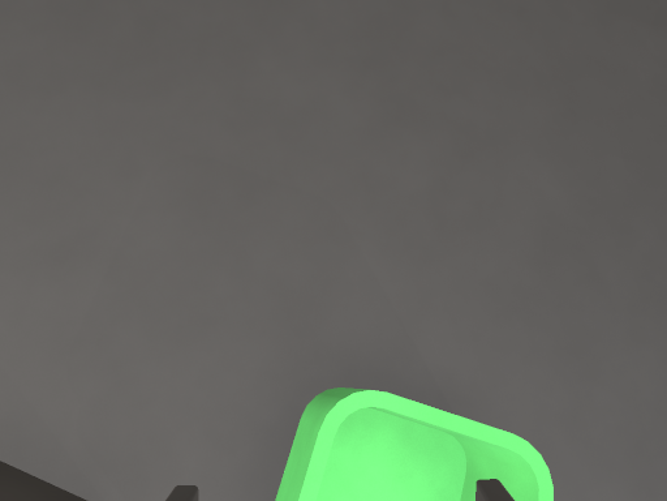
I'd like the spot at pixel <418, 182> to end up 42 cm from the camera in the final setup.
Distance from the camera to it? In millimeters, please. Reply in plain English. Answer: 337 millimetres.
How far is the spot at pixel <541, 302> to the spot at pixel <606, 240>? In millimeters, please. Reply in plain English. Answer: It's about 72 millimetres.
